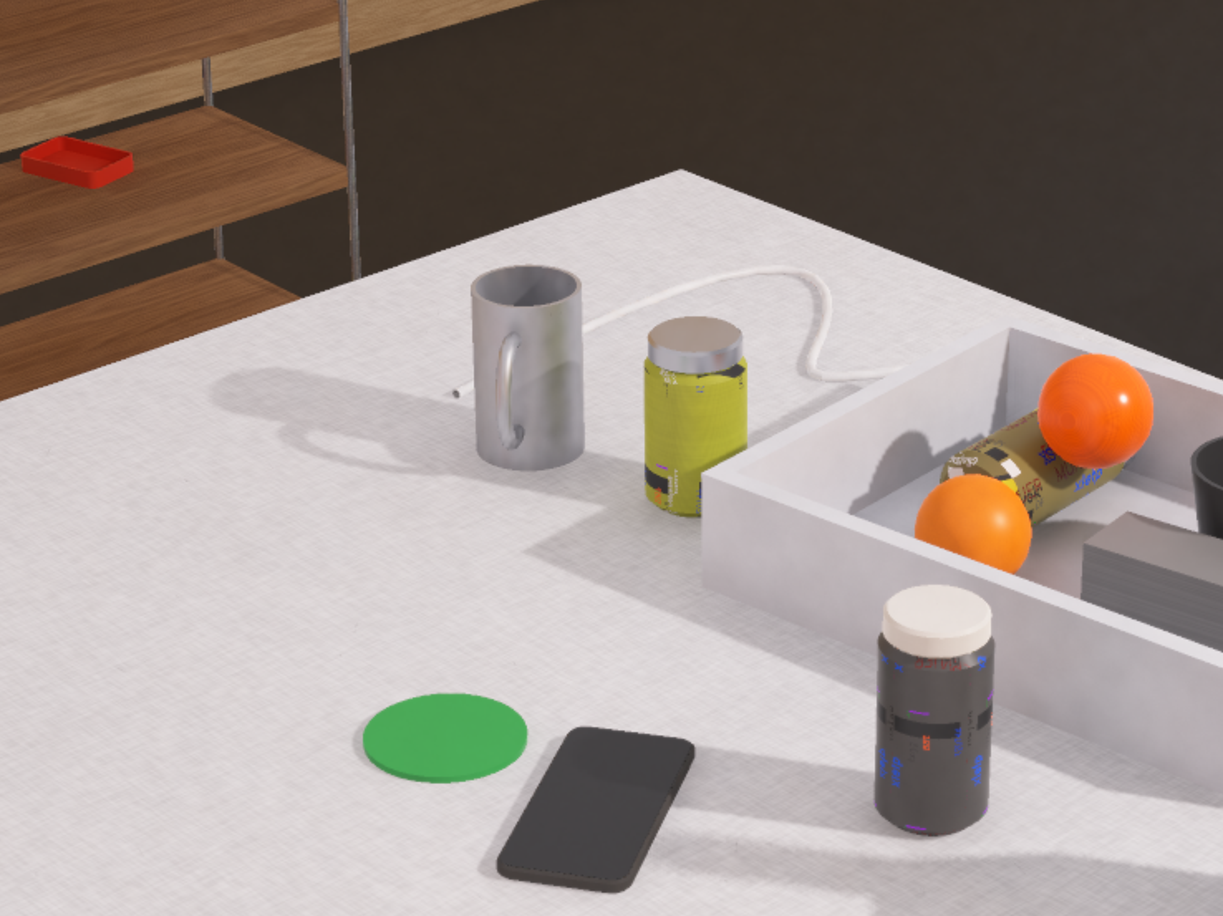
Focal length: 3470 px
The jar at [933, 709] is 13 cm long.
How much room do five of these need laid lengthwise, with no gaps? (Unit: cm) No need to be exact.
65 cm

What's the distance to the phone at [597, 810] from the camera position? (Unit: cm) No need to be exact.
~181 cm

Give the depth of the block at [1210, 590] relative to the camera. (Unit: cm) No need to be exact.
~193 cm

